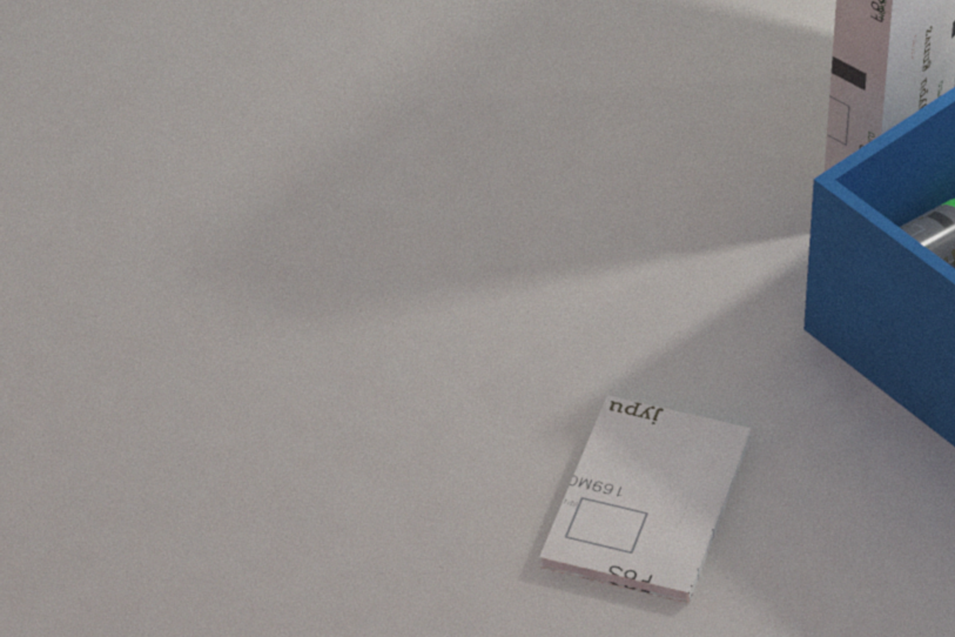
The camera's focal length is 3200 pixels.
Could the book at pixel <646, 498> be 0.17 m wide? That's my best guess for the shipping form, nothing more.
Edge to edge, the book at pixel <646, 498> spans 0.12 m.
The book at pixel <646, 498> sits 2.45 m from the camera.
